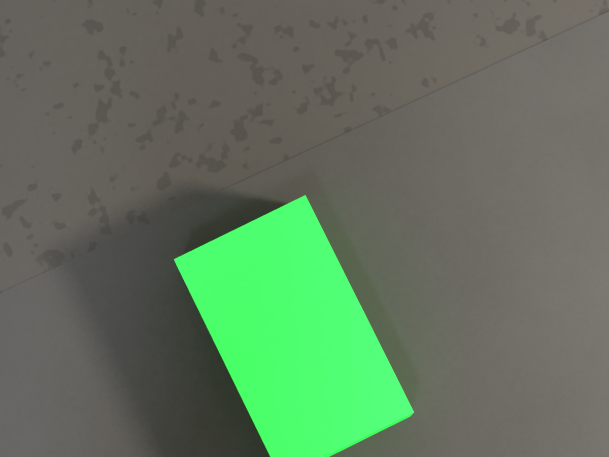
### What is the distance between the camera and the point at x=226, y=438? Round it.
0.6m

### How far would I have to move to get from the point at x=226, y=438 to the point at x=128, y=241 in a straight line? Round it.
0.06m

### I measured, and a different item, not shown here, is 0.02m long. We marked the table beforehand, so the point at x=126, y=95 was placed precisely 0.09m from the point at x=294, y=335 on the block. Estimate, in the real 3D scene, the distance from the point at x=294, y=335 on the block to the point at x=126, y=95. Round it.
0.09m

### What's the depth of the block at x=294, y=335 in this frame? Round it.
0.58m

